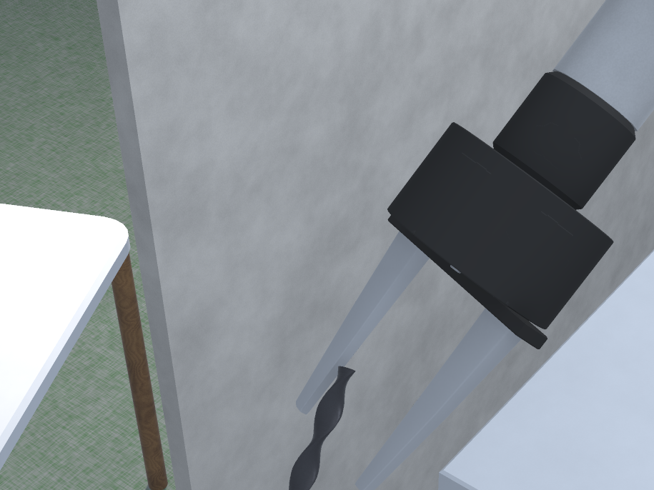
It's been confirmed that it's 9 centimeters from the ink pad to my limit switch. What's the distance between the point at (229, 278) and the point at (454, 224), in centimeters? Roughly 50 centimeters in a straight line.
